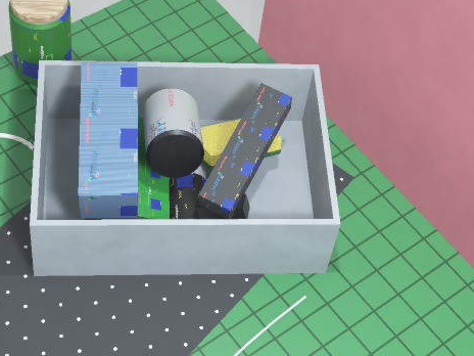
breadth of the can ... 0.07 m
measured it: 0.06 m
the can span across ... 0.06 m
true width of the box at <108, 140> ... 0.06 m
